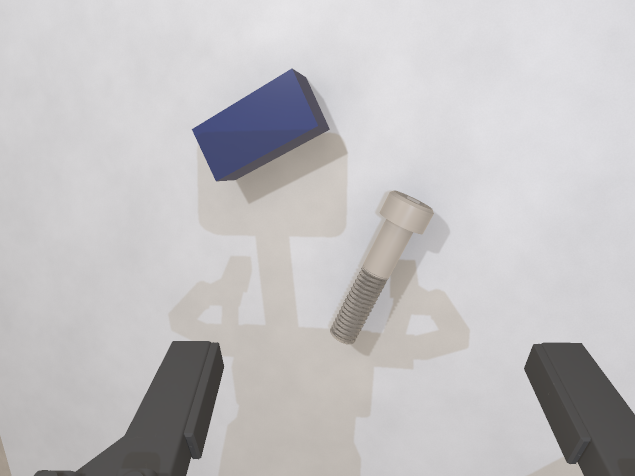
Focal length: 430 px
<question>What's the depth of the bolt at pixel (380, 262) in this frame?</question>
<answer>Approximately 0.274 m.</answer>
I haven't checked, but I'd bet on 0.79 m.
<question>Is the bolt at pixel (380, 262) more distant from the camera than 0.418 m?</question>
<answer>No.</answer>
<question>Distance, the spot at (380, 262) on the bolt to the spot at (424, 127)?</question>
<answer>Approximately 0.092 m.</answer>
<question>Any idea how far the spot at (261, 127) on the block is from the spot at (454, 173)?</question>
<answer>Approximately 0.129 m.</answer>
